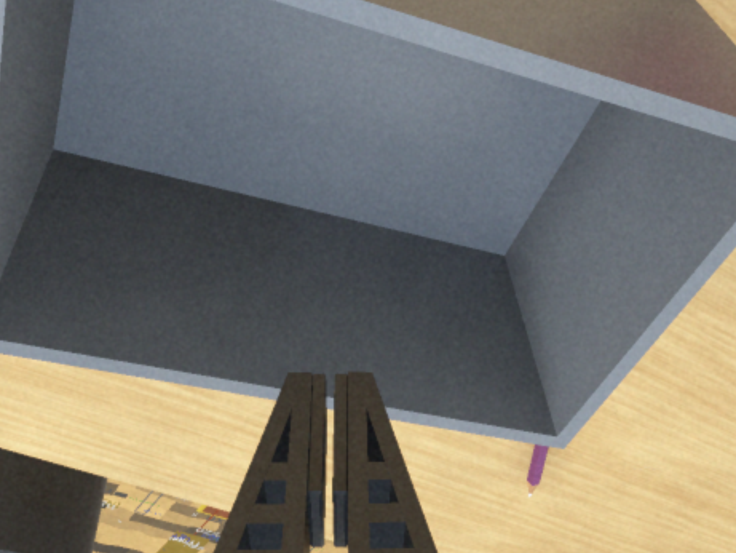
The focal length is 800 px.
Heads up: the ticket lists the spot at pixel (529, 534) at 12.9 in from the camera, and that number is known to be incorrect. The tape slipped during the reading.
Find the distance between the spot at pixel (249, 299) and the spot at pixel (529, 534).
As the crow flies, the spot at pixel (249, 299) to the spot at pixel (529, 534) is 10.9 in.
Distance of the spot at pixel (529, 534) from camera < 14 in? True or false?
False
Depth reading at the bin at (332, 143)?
Along the camera's viewing axis, the bin at (332, 143) is 10.1 in out.
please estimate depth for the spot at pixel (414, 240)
The depth at the spot at pixel (414, 240) is 11.2 in.
